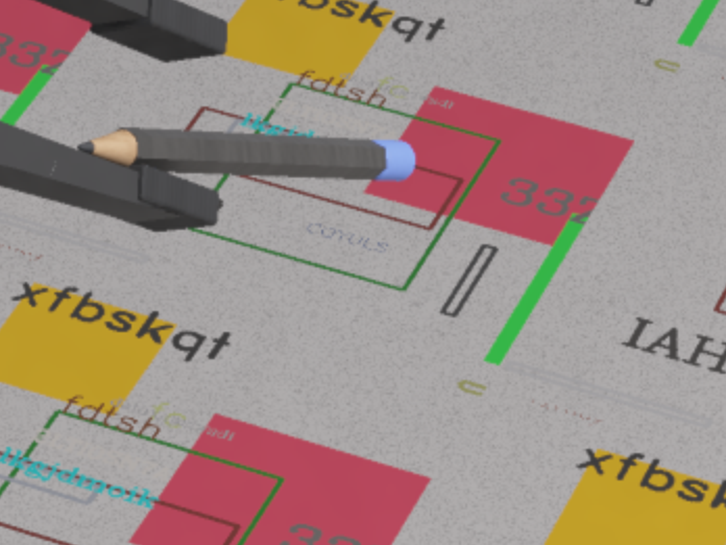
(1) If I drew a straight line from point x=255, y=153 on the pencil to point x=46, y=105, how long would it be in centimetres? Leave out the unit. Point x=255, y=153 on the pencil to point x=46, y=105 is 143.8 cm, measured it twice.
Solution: 143.8
